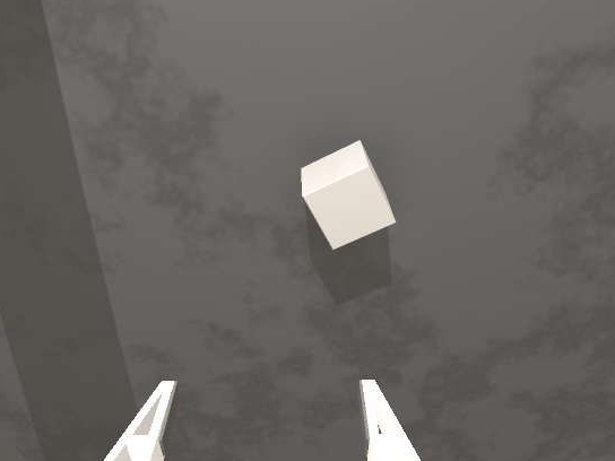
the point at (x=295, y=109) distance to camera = 32.9 centimetres
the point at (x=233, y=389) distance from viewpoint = 45.7 centimetres
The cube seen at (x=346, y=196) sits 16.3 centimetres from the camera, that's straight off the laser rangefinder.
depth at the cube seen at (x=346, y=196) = 16.3 centimetres
